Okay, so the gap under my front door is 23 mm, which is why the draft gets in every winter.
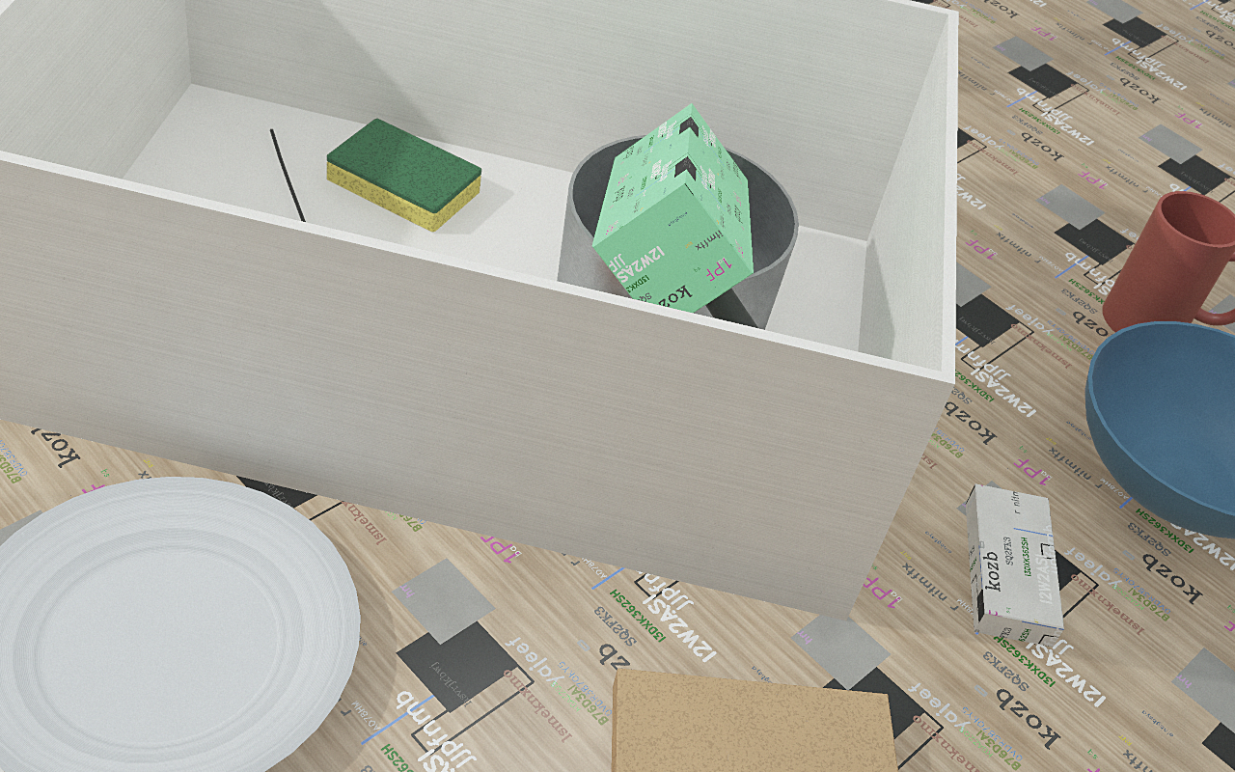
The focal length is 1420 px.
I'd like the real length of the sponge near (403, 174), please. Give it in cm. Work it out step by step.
Distance ≈ 112.9 cm
Edges: (343, 143), (465, 204)
Apparent span = √((465 - 343)² + (204 - 143)²) = 136 px
Physical span = distance · apparent span / focal length = 112.9 · 136 / 1420 = 10.8 cm
